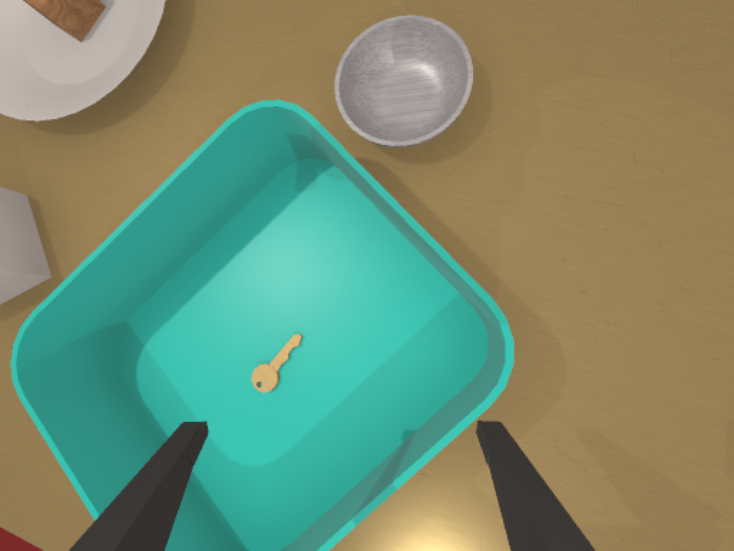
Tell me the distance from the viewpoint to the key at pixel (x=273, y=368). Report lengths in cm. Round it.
28 centimetres.
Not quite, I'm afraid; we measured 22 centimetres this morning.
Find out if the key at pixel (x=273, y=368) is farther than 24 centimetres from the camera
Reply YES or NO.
NO
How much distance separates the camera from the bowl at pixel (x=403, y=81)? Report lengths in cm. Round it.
23 centimetres from the camera.
